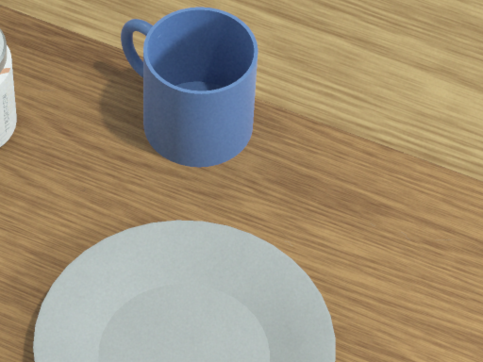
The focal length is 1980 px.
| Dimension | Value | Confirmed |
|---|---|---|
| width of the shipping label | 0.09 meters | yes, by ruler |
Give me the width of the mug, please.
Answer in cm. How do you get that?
Distance from the camera ≈ 155.3 cm
Edges: (143, 98), (255, 75)
Size in the image = √((255 − 143)² + (98 − 75)²) = 114 px
Actual size = distance from the camera × size in the image ÷ focal length = 155.3 × 114 ÷ 1980 = 8.9 cm
